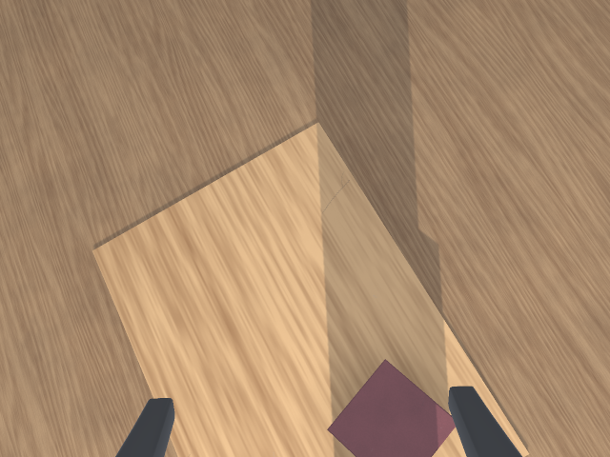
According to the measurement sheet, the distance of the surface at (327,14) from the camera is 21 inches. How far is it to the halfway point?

That comes to 10.5 inches.

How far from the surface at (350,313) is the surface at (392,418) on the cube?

I get 4.1 inches.

